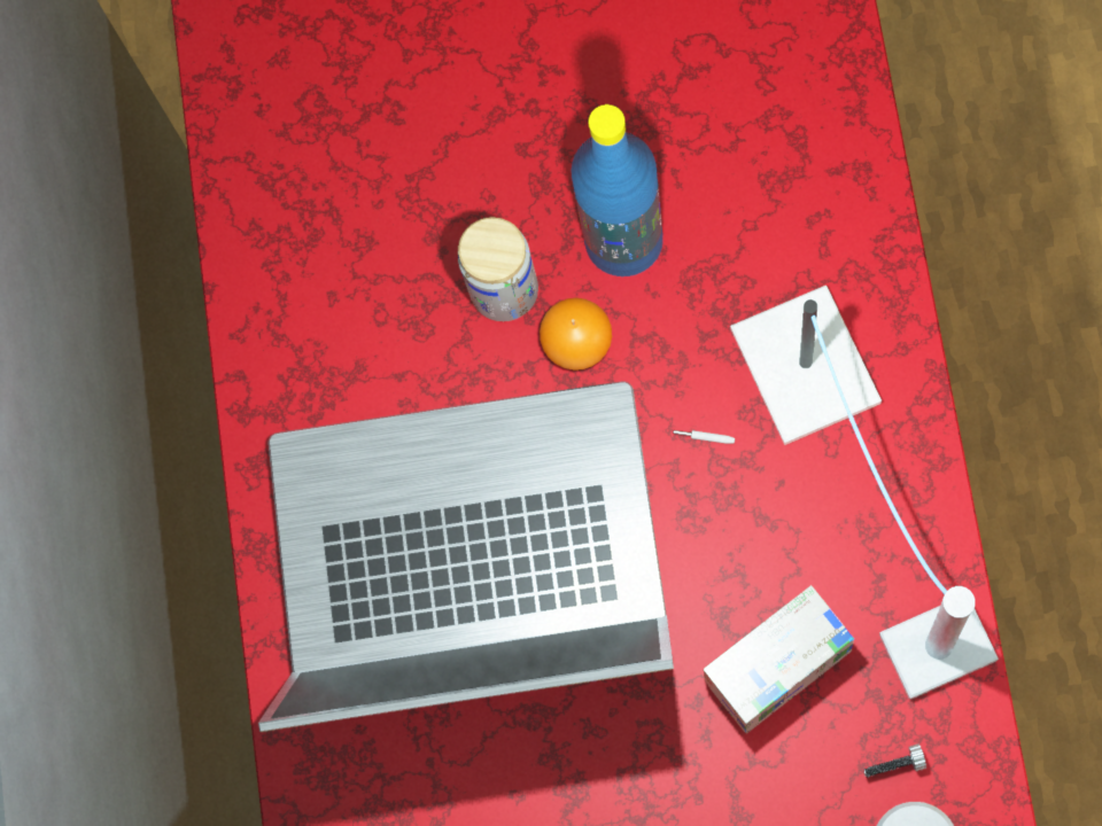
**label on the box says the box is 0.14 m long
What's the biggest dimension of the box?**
I'll go with the given 0.14 m.

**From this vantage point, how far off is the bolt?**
2.38 m from the camera.

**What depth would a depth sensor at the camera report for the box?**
Depth: 2.35 m.

